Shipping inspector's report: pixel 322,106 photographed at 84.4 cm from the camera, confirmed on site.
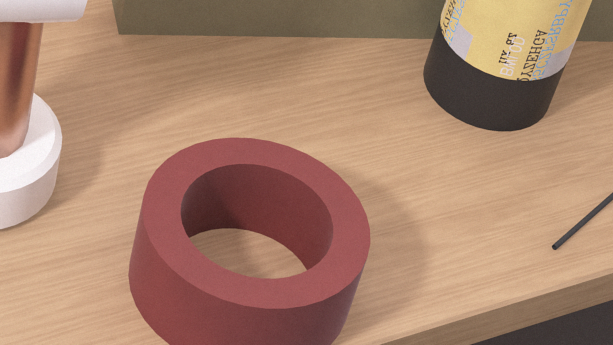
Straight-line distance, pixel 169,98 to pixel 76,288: 11.7 cm.
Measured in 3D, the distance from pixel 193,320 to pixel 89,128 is 12.4 cm.
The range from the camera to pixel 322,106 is 84.4 cm.
